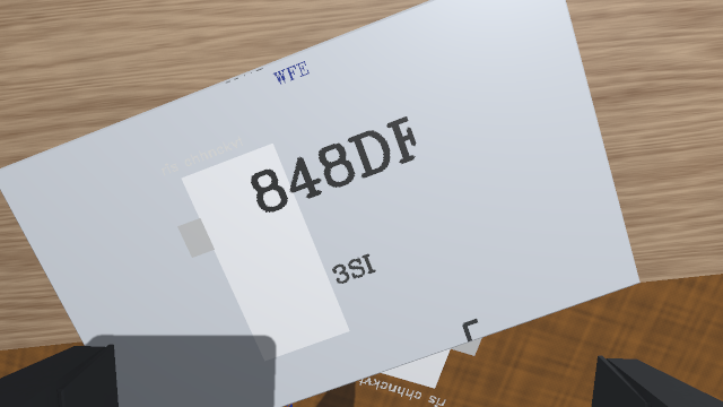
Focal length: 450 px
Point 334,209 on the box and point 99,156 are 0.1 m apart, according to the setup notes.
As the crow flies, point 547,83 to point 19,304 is 0.35 m.
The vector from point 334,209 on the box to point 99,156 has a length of 0.1 m.
